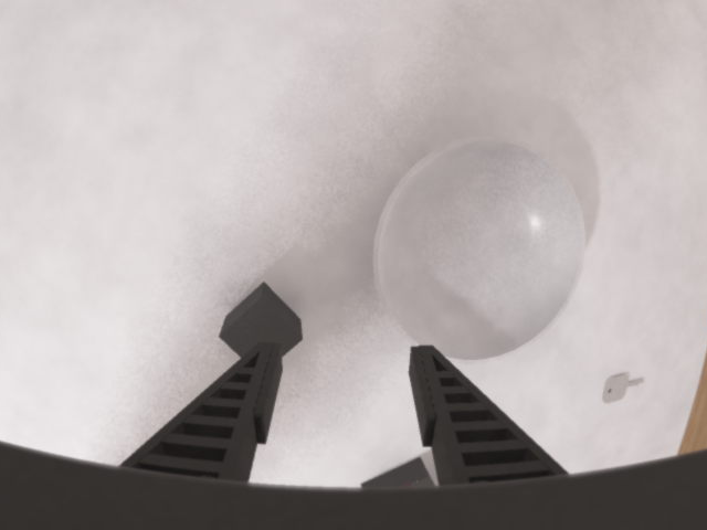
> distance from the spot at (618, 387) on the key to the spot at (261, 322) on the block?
0.307 m
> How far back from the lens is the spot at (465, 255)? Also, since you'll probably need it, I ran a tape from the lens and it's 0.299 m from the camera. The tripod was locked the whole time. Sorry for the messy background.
0.299 m
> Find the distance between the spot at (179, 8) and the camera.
0.241 m
